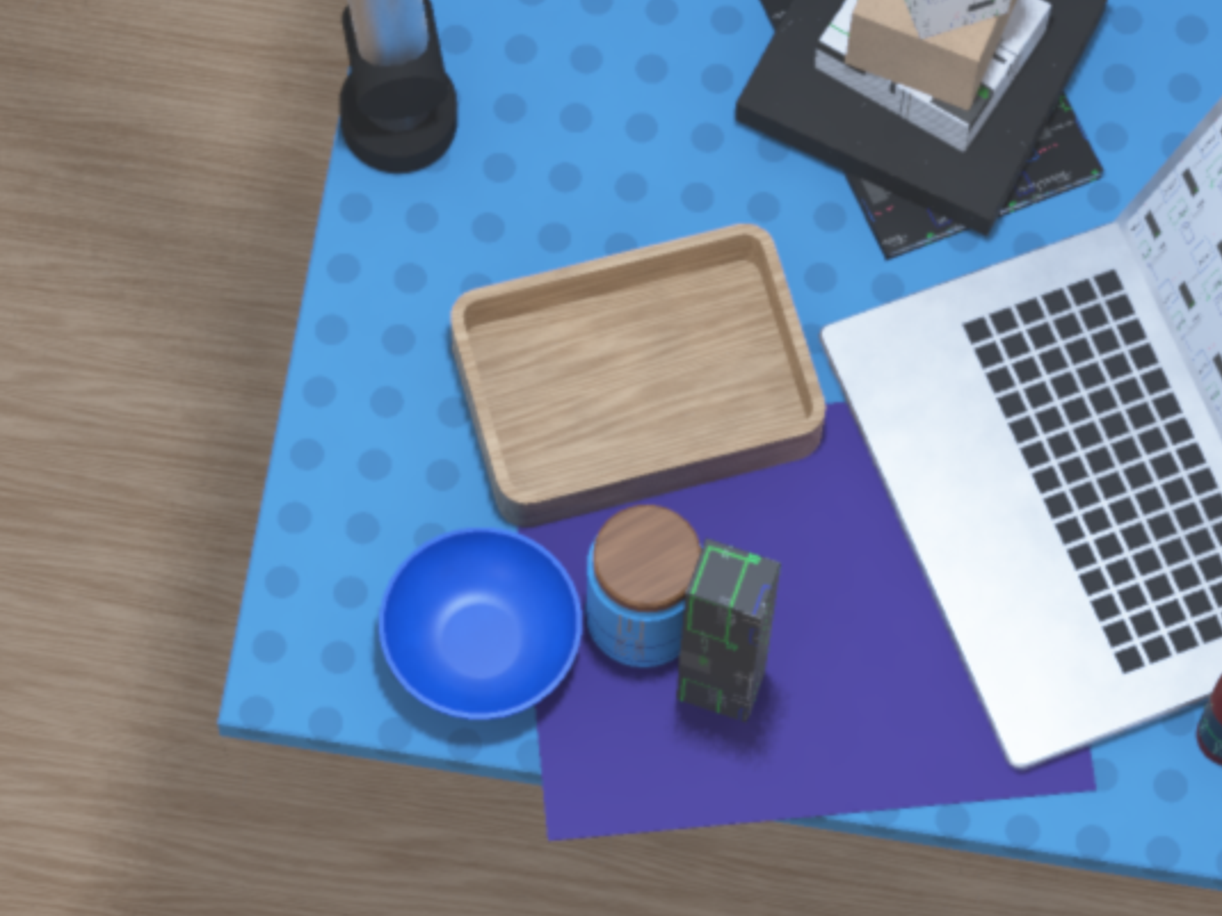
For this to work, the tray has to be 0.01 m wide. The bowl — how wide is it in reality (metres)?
About 0.13 m across.

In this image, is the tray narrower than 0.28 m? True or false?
True.

